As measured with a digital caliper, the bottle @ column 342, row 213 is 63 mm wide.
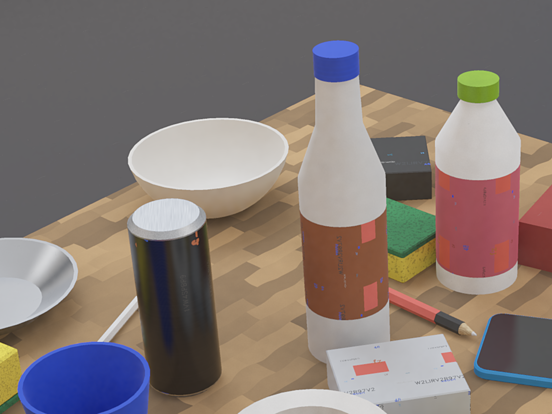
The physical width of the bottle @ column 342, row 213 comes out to 63 mm.
